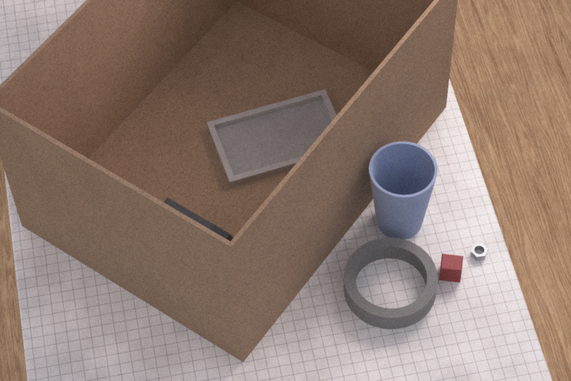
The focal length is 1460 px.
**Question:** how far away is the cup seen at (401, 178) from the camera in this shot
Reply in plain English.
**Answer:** Looks like 1.58 meters.

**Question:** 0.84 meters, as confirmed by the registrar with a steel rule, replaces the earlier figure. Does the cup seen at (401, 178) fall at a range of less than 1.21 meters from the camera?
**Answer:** yes

